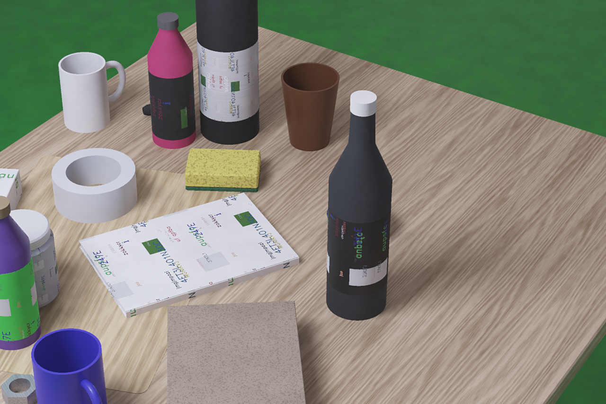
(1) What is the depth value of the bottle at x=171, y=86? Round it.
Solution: Close to 203 cm.
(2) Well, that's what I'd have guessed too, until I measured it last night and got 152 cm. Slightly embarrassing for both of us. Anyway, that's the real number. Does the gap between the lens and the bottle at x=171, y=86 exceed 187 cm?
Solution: no
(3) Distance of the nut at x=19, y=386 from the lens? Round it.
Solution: Depth: 124 cm.
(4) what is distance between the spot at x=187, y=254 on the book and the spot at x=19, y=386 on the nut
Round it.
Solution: It comes to 23 cm.
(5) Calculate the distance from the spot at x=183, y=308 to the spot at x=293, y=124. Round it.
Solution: Straight line: 33 cm.
